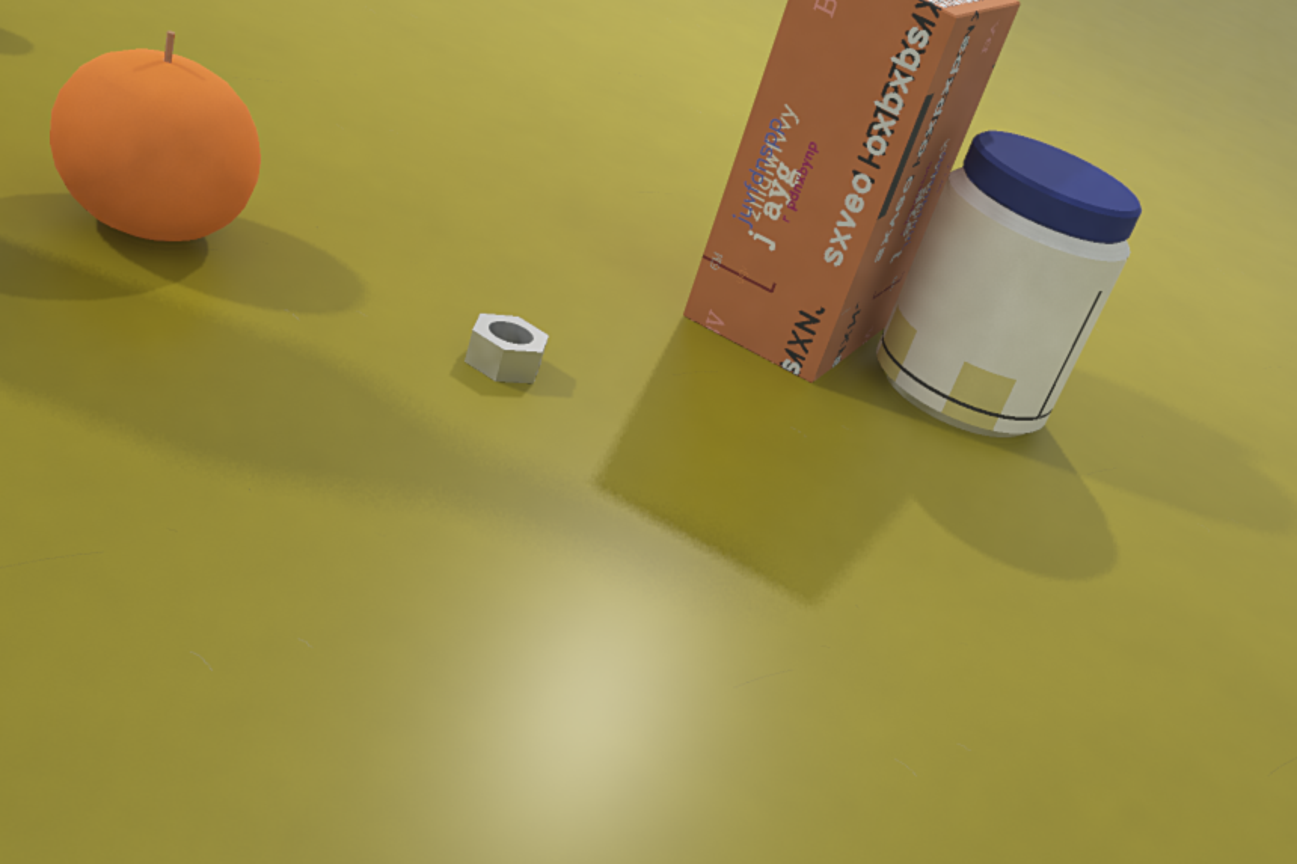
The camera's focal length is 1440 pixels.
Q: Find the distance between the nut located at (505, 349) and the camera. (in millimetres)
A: 516 millimeters
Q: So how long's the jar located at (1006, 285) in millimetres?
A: 127 millimeters
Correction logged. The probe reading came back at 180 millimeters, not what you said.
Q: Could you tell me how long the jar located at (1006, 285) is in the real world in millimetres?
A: 180 millimeters
